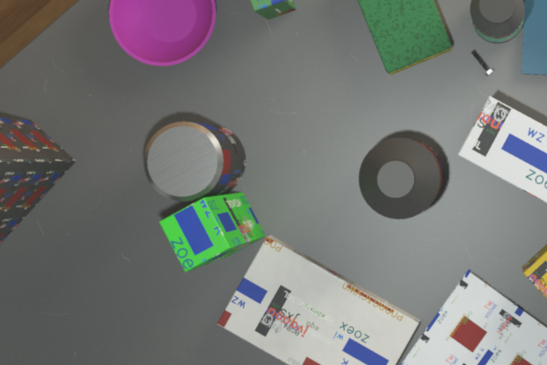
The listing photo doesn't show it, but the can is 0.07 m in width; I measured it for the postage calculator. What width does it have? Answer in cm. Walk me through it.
Actual size ≈ 7.0 cm (your figure)
Answer: 7.0 cm
